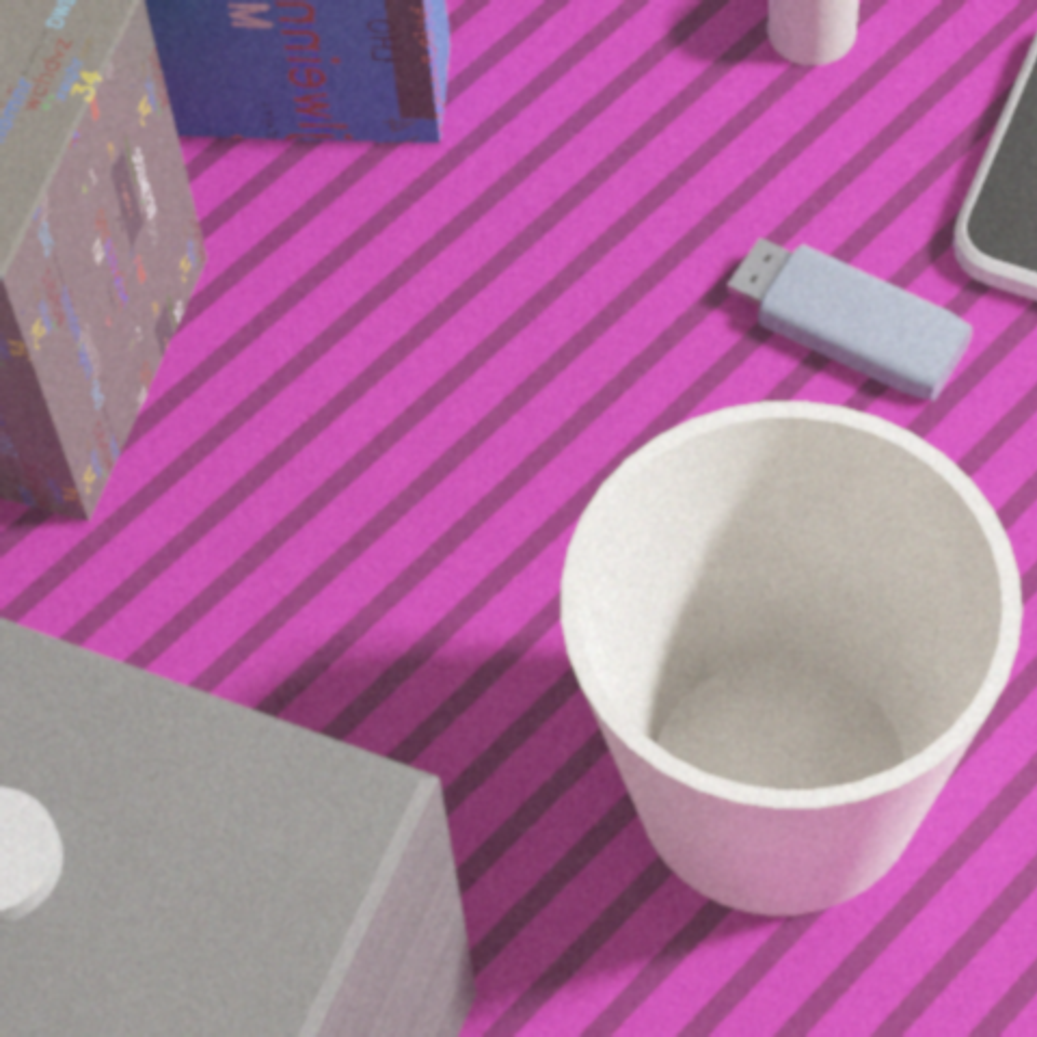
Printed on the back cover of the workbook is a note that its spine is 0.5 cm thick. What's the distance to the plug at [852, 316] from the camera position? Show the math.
Real size ≈ 5.1 cm
Edge pixels: (742, 265), (953, 365)
Apparent size = √((953 − 742)² + (365 − 265)²) = 233 px
Focal length ≈ 2930 px
Distance = focal length × real size / apparent size = 2930 × 5.1 / 233 = 64.1 cm
